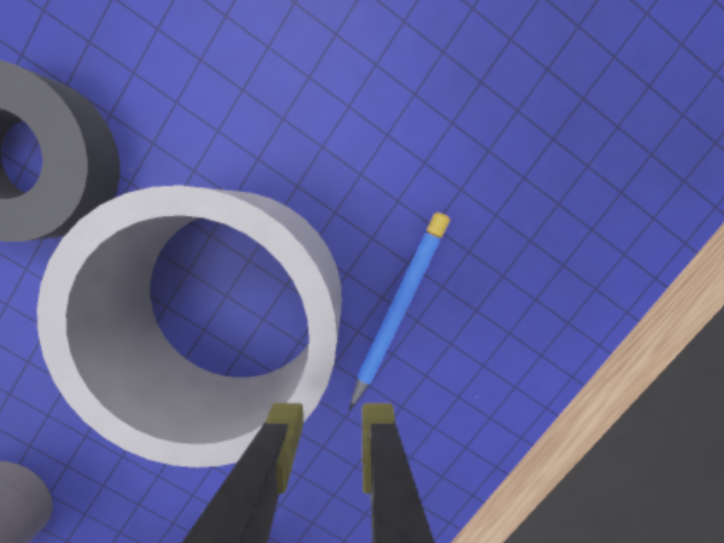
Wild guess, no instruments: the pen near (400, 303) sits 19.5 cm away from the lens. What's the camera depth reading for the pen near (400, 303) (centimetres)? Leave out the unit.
15.8

